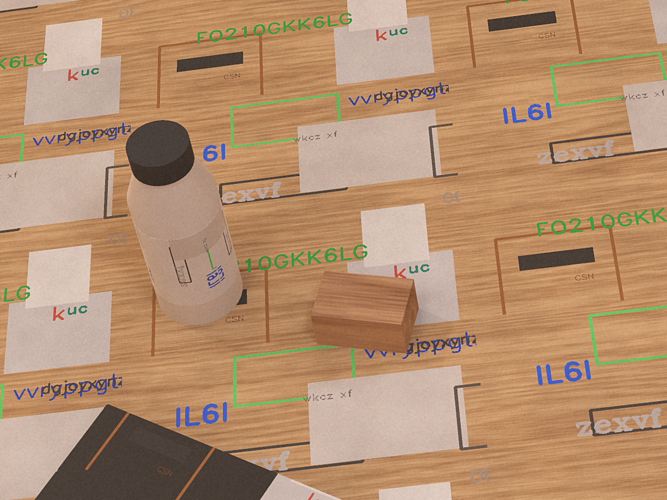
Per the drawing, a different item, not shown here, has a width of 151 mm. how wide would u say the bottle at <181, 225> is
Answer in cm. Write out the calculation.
Depth ≈ 101.1 cm
Opposite edges: (137, 235), (223, 209)
Size in the image = √((223 − 137)² + (235 − 209)²) = 90 px
Focal length ≈ 2130 px
Actual size = depth × size in the image ÷ focal length = 101.1 × 90 ÷ 2130 = 4.3 cm
